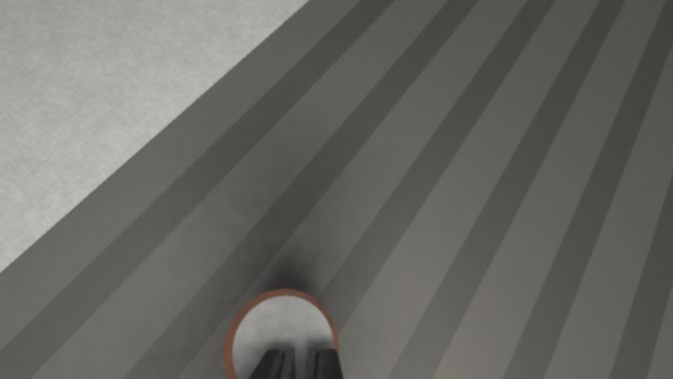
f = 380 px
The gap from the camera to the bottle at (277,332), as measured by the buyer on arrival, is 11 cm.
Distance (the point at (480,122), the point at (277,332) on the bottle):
24 cm
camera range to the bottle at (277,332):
11 cm
